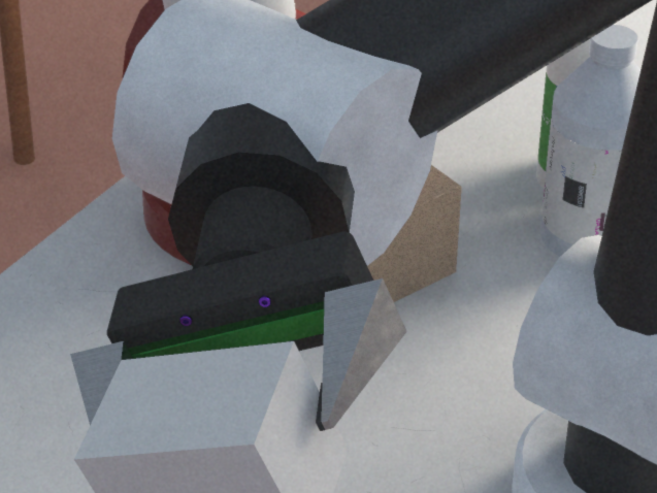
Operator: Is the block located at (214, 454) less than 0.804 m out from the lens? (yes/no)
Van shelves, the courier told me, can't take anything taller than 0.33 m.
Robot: Yes.
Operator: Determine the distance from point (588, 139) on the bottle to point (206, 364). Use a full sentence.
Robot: Measured in 3D, the distance from point (588, 139) on the bottle to point (206, 364) is 0.592 m.
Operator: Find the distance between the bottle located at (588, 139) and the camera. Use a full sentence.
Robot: Seen from the camera, the bottle located at (588, 139) lies at a depth of 1.25 m.
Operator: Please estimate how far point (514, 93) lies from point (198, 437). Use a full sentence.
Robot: In the real scene, point (514, 93) and point (198, 437) are separated by 0.843 m, point to point.
